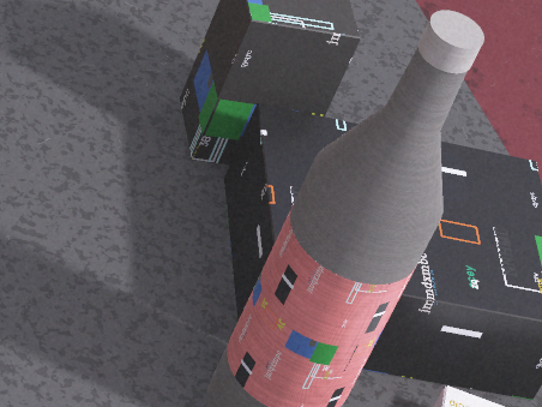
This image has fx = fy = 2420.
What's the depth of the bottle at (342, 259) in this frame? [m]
1.3 m
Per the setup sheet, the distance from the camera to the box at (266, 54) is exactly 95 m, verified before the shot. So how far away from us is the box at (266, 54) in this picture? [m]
About 1.52 m, going by the photo. Is 95 m a typo?
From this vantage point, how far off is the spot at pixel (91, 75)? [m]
1.6 m
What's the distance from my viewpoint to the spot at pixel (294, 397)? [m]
1.37 m
